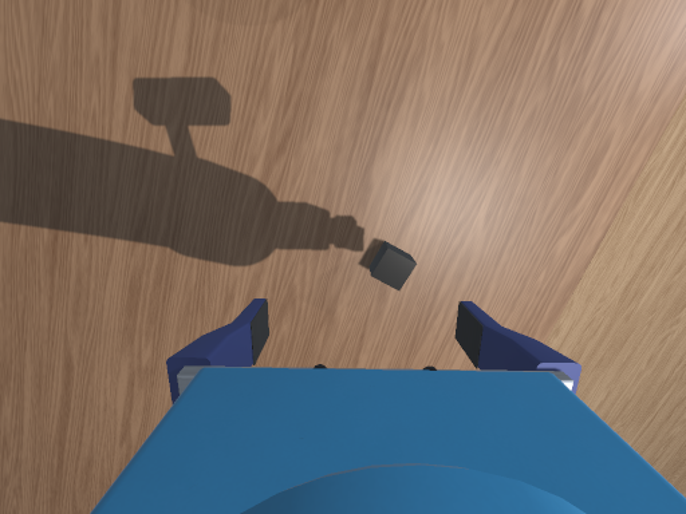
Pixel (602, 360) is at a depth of 109.8 centimetres.
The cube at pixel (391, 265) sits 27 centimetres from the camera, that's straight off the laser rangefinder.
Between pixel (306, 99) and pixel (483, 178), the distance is 17 centimetres.
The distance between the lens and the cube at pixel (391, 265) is 27 centimetres.
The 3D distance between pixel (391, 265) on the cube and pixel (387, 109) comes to 13.4 centimetres.
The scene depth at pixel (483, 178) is 27.6 centimetres.
